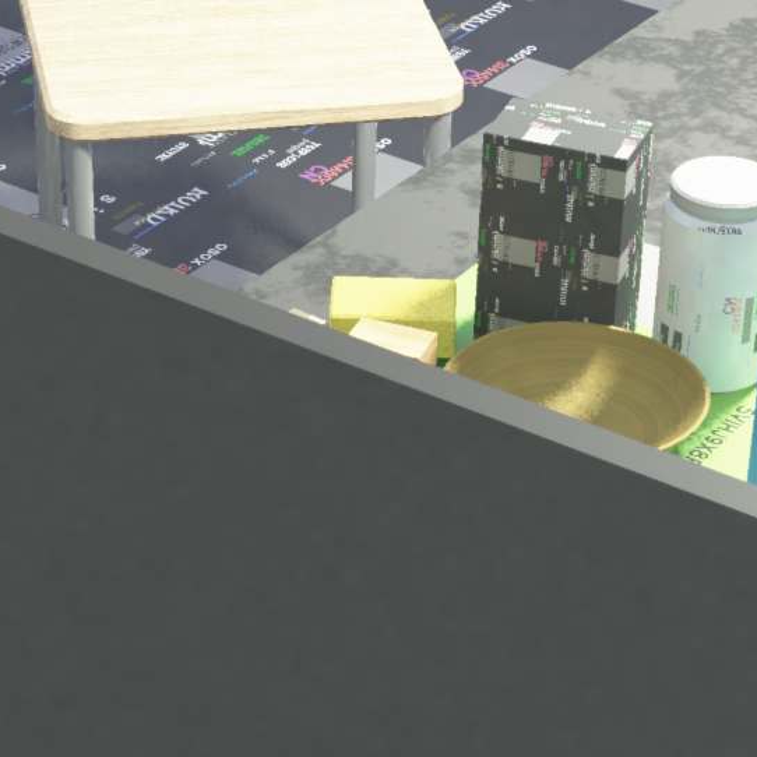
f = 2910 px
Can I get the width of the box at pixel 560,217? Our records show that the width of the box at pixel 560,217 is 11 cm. 11 cm wide.
